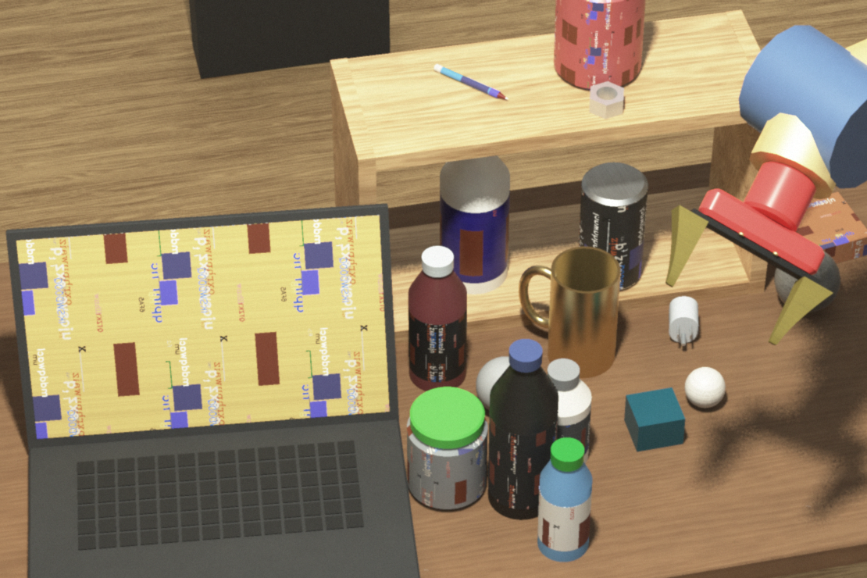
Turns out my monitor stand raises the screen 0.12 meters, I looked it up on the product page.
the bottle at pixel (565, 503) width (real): 0.05 meters
